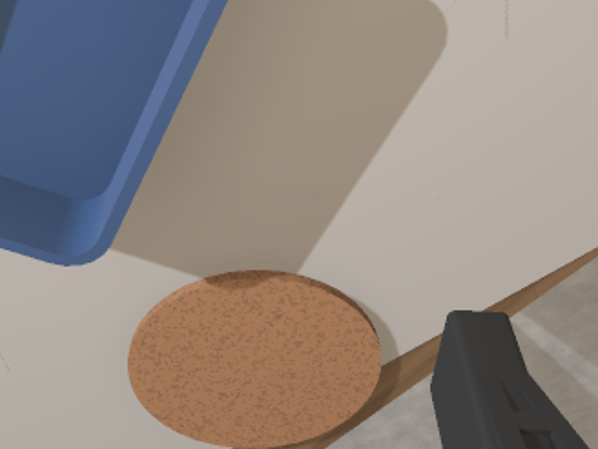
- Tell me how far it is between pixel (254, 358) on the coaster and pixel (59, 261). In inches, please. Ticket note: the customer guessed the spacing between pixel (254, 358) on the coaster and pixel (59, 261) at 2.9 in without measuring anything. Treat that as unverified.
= 3.8
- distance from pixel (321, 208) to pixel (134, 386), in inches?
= 4.2
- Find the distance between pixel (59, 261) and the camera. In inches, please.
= 9.4
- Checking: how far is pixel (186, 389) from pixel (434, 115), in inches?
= 5.7
